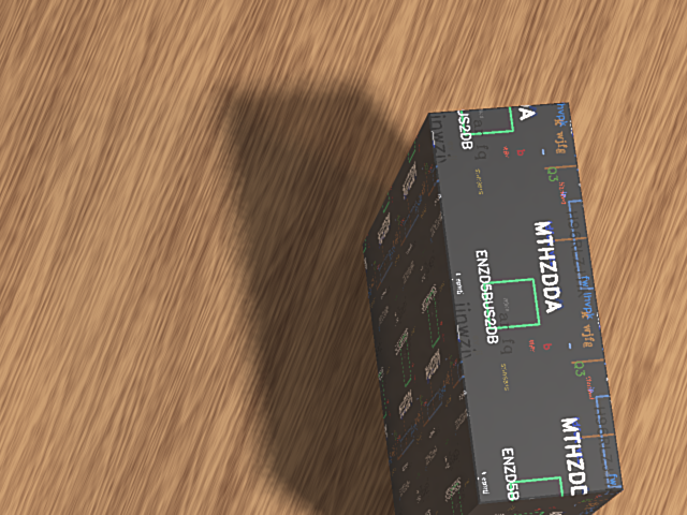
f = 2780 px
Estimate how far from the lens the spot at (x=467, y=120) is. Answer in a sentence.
It's roughly 45.2 inches from the lens.

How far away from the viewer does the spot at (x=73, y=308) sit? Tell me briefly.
Estimated at 52.4 inches.

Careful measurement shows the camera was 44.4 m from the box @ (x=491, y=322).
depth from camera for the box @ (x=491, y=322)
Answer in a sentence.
About 44.4 inches, going by the photo. Is 44.4 m a typo?

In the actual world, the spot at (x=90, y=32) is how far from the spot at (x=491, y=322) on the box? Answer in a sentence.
The distance is about 13 inches.

